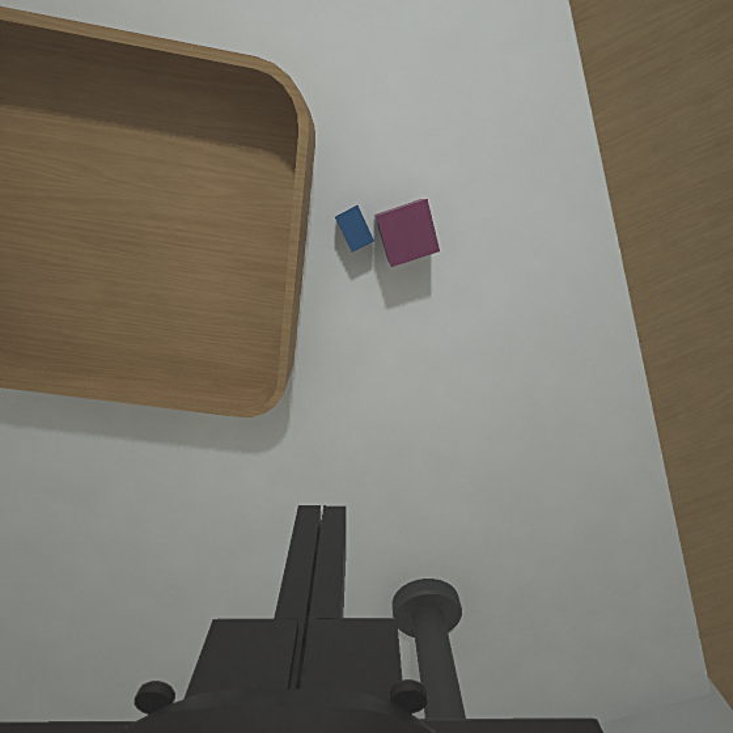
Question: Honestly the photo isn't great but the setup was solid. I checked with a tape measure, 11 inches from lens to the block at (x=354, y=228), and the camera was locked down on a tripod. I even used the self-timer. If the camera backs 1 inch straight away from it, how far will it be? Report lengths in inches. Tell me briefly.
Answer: That would be 12 inches.

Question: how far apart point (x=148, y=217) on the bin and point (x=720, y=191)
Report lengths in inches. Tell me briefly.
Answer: I get 49 inches.

